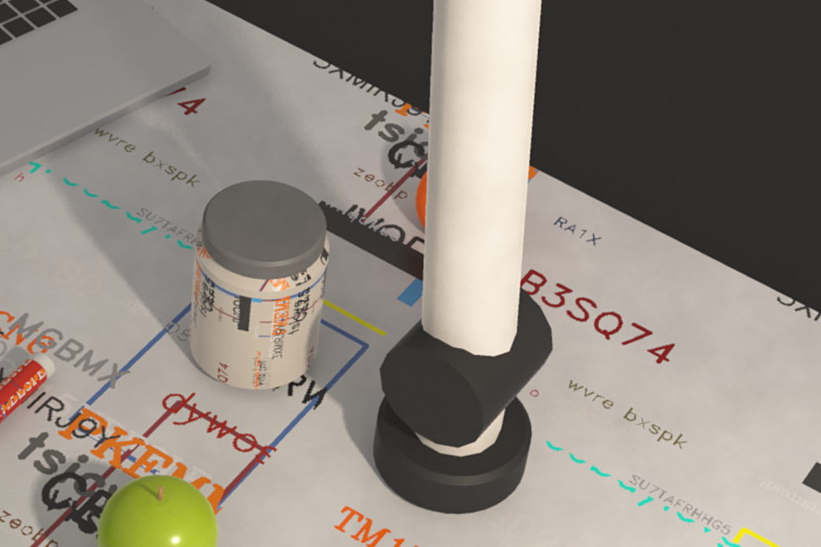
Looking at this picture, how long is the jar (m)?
~0.13 m

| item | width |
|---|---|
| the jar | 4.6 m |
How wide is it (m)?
It looks closer to 0.08 m, so I'd double-check that 4.6 m.

